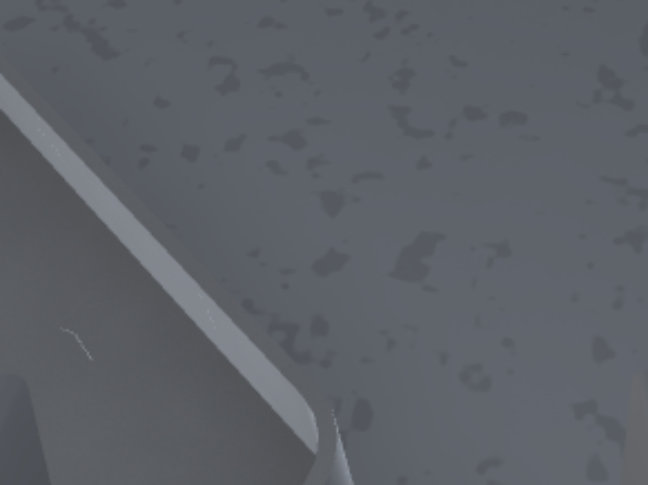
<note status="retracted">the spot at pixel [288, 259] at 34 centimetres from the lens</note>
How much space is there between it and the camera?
27.2 centimetres
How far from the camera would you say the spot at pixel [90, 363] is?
25.8 centimetres
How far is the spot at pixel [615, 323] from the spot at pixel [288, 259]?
8 centimetres
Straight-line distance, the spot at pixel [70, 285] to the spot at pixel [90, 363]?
2.4 centimetres
